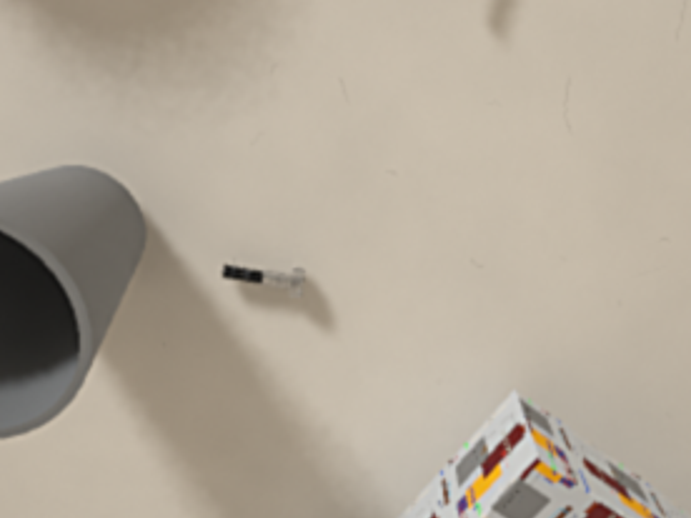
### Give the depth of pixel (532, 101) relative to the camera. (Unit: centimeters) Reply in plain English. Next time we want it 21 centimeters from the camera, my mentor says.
I'd say 29.4 centimeters.

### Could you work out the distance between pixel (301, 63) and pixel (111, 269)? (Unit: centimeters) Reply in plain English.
Around 9.8 centimeters, point to point.

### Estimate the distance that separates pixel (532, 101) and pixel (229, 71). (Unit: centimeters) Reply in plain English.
Just about 10.7 centimeters.

